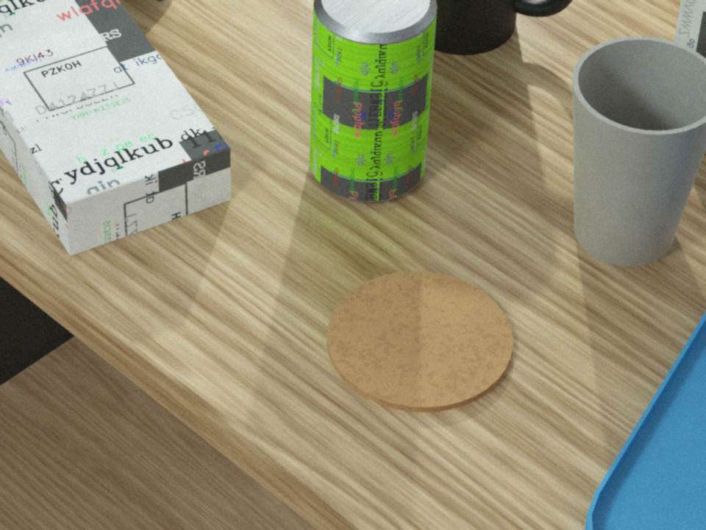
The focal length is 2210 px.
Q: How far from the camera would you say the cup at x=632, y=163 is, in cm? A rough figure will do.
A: 114 cm.
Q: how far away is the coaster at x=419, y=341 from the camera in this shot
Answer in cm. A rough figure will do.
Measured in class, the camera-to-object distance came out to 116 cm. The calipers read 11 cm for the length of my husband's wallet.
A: 116 cm.
